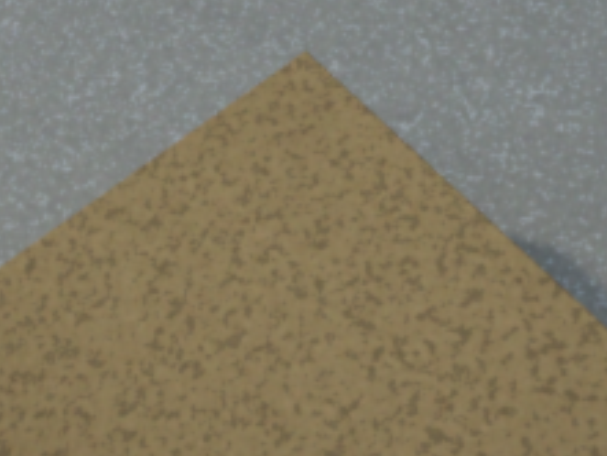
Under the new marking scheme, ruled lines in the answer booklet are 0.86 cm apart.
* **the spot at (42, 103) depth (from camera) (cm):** 30.5
